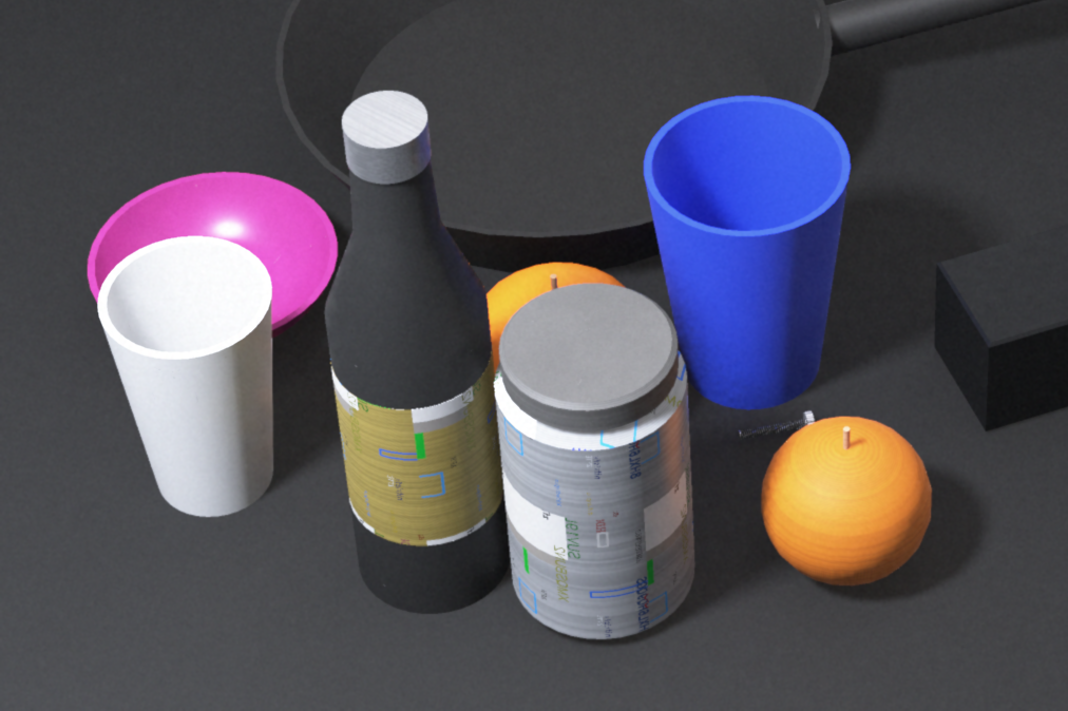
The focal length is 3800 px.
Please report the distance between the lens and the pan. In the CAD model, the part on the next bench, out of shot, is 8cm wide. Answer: 169cm
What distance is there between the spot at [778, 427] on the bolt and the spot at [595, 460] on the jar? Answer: 16cm
